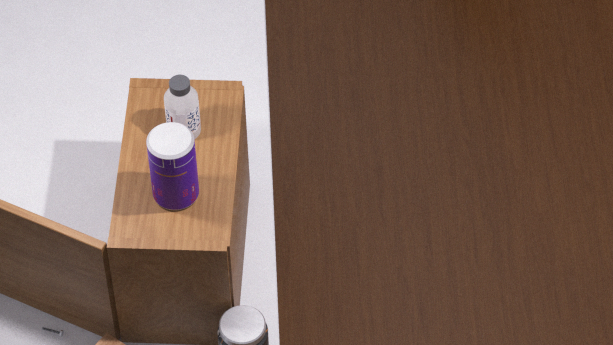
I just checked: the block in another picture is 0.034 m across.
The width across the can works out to 0.06 m.
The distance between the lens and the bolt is 2.94 m.
